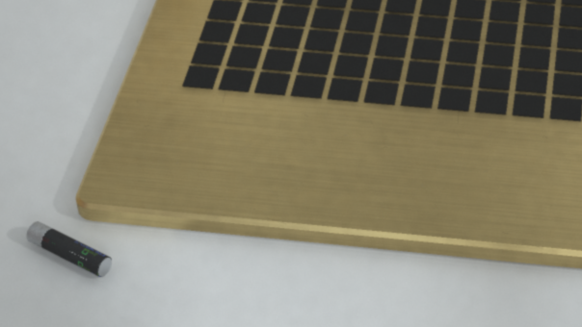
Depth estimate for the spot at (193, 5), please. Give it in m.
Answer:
0.844
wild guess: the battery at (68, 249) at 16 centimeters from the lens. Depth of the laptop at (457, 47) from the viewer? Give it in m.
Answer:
0.805
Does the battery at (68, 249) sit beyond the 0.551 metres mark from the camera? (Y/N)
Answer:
Y
